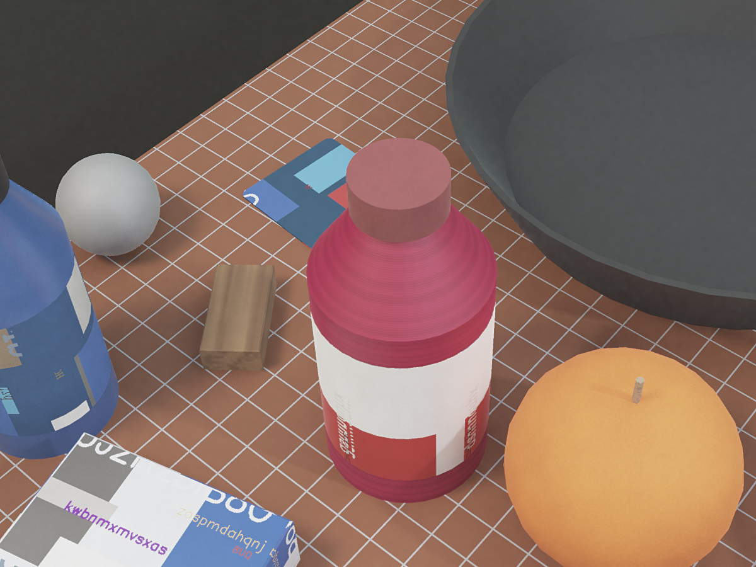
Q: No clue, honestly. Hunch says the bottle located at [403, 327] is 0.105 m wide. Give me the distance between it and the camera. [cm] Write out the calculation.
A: Physical size ≈ 5.7 cm
Edge pixels: (311, 316), (494, 324)
Apparent size = √((494 − 311)² + (324 − 316)²) = 183 px
Focal length ≈ 1140 px
Distance from the camera = focal length × physical size ÷ apparent size = 1140 × 5.7 ÷ 183 = 35.5 cm
